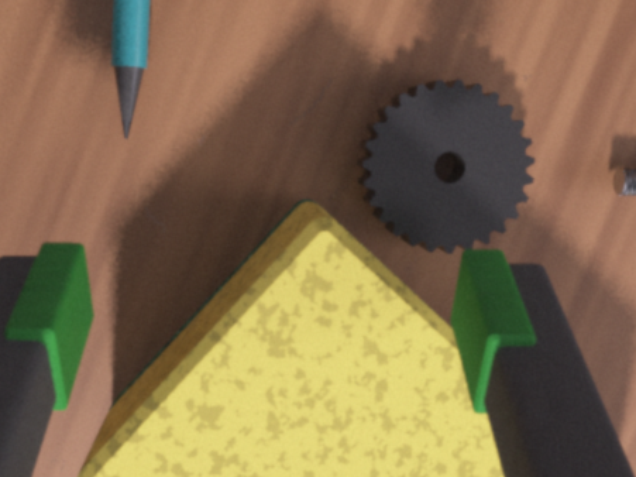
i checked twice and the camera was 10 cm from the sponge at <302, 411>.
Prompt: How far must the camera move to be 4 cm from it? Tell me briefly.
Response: Going by the figure you gave, it's 6 cm.

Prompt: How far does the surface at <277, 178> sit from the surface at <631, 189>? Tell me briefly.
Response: I get 5.4 cm.

